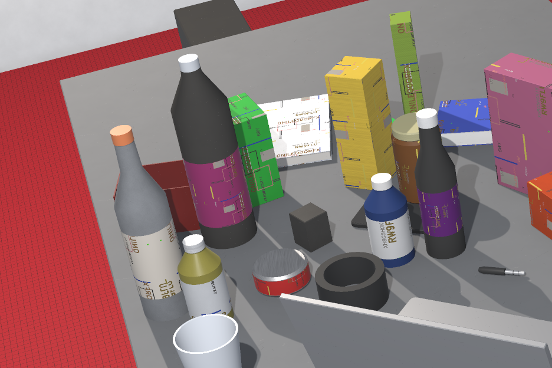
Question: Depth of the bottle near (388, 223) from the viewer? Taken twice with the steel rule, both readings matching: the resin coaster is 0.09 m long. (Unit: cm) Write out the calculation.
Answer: Physical span ~ 14.5 cm
Edge pixels: (379, 173), (396, 266)
Span in pixels = sqrt((396 - 379)**2 + (266 - 173)**2) = 95 px
Focal length ~ 1480 px
Distance from the camera = focal length * physical span / span in pixels = 1480 * 14.5 / 95 = 225.9 cm
